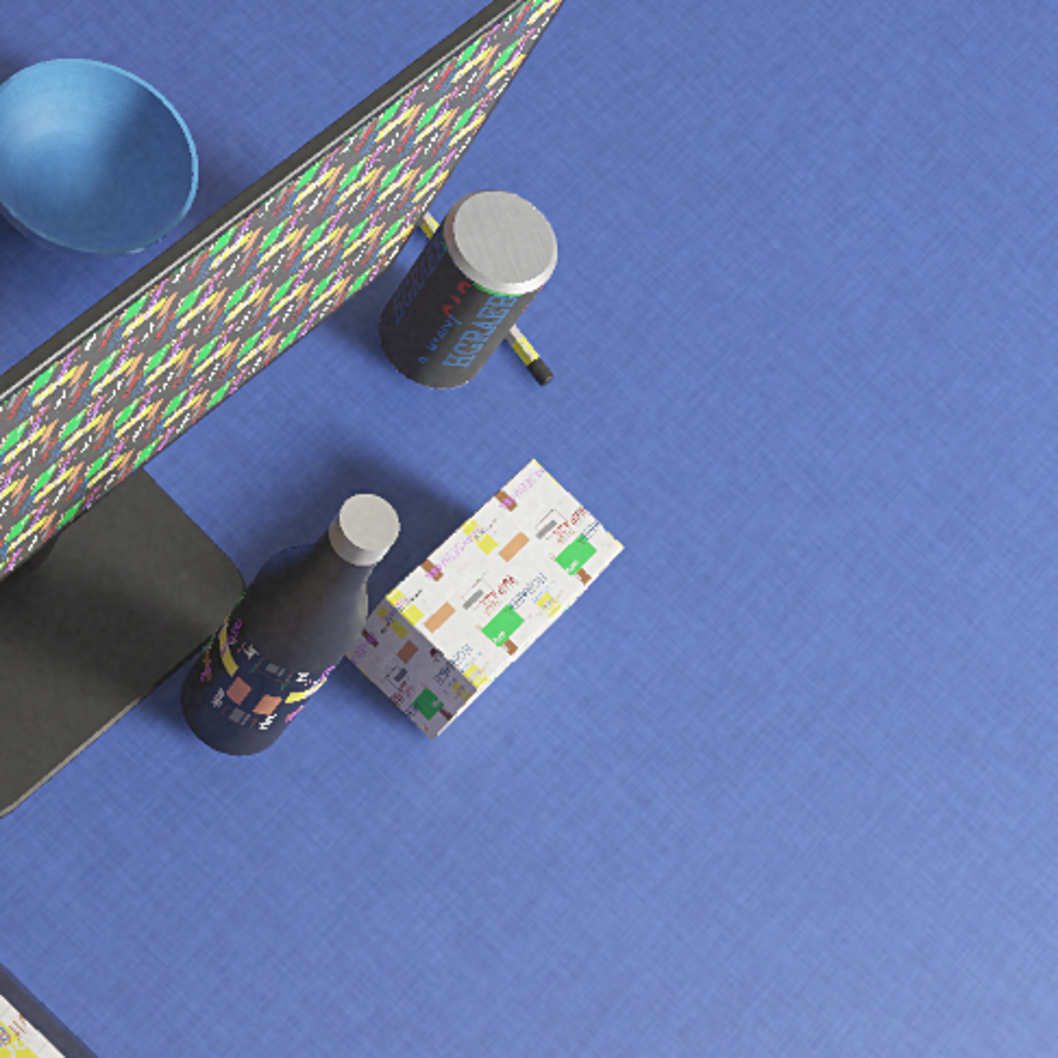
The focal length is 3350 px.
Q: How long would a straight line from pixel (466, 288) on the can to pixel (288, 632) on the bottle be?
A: 0.27 meters.
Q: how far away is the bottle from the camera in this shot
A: 1.66 meters.
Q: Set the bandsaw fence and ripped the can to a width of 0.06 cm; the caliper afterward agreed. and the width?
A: Roughly 0.06 meters. The 0.06 cm figure must have the wrong number or unit.
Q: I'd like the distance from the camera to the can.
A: 1.83 meters.
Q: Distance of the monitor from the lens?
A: 1.54 meters.
